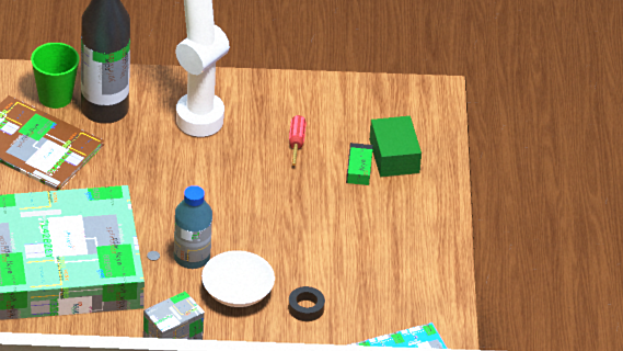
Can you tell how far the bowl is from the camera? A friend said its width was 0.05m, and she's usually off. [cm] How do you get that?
True size: about 10.5 cm
Edge pixels: (203, 279), (273, 279)
Size in pixels = 273 - 203 = 70 px
Focal length: about 3310 px
Depth = focal length * true size / size in pixels = 3310 * 10.5 / 70 = 496.5 cm
